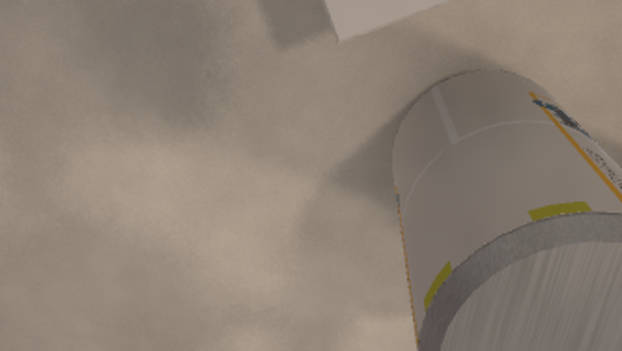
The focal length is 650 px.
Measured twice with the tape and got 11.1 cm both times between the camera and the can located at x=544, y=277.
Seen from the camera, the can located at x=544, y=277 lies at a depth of 11.1 cm.
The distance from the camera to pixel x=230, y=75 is 21.2 cm.
